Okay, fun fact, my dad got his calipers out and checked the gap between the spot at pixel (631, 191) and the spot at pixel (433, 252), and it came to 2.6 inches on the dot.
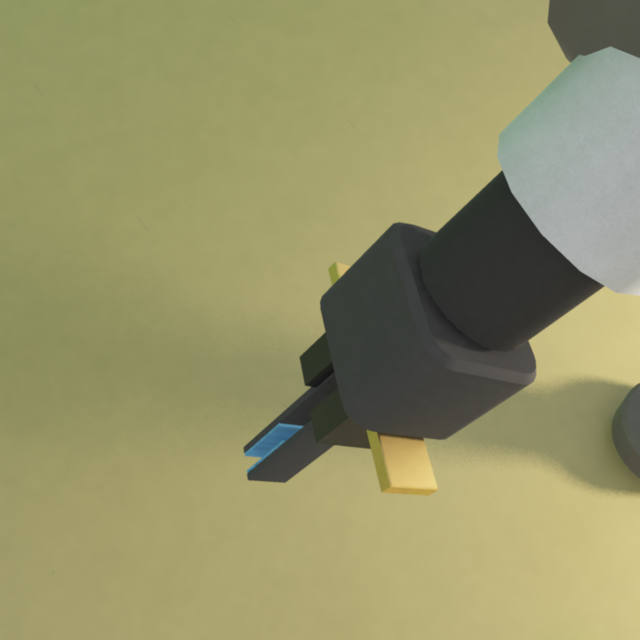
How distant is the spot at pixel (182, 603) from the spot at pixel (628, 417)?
16.3 inches
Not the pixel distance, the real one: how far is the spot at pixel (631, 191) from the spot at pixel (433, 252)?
2.6 inches
